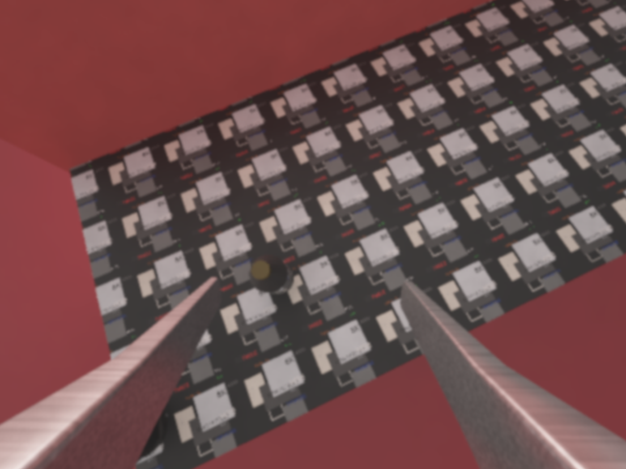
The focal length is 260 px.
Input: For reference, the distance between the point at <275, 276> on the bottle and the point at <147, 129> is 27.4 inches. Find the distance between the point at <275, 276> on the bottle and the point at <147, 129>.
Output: 27.4 inches
